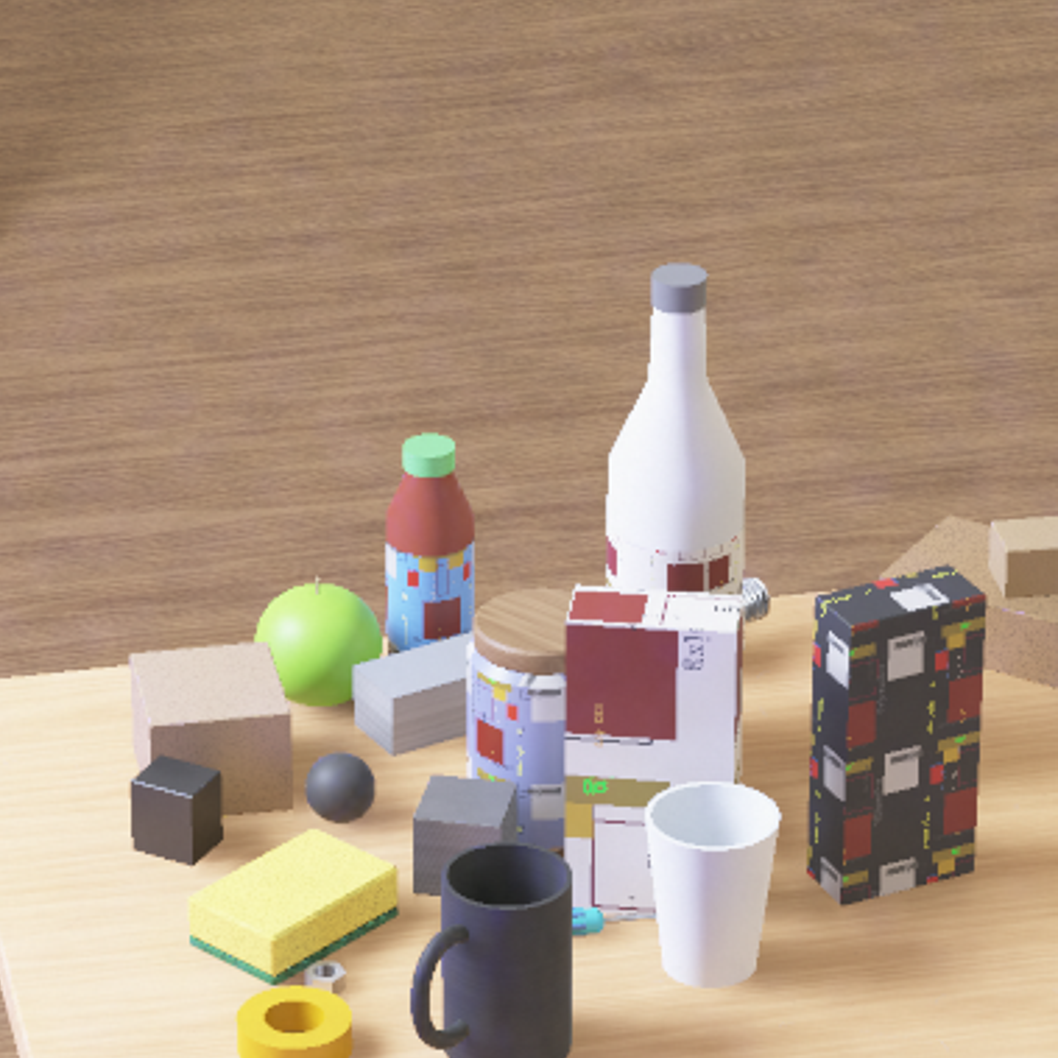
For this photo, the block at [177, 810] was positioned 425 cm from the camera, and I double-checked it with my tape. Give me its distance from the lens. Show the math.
Distance from the camera ≈ 425.0 cm (from the question)
So the depth is 425.0 cm.
